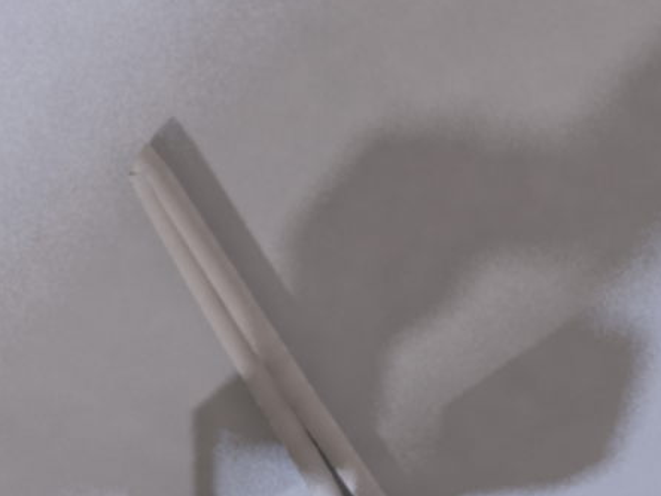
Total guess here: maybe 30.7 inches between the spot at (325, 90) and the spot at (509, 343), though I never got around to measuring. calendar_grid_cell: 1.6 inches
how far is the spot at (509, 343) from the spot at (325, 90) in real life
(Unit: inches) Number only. 2
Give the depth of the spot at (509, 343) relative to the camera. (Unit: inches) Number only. 4.4
